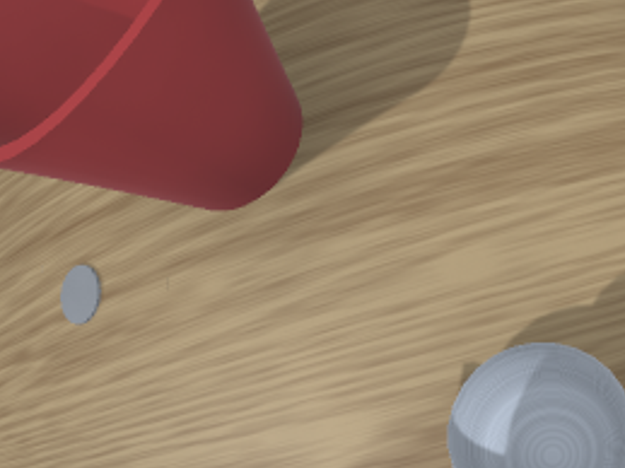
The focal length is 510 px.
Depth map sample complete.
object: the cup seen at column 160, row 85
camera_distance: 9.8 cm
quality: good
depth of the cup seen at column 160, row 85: 9.8 cm
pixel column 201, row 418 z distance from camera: 16.8 cm
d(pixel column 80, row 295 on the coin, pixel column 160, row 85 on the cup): 12.6 cm
